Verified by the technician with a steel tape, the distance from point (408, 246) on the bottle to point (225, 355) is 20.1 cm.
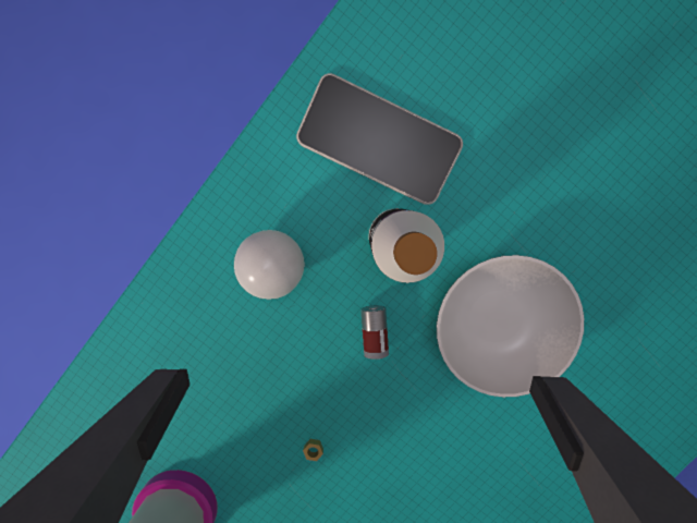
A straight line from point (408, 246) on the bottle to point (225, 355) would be 20.1 cm long.
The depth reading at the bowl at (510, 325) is 34.2 cm.
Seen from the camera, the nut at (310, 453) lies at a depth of 36.1 cm.
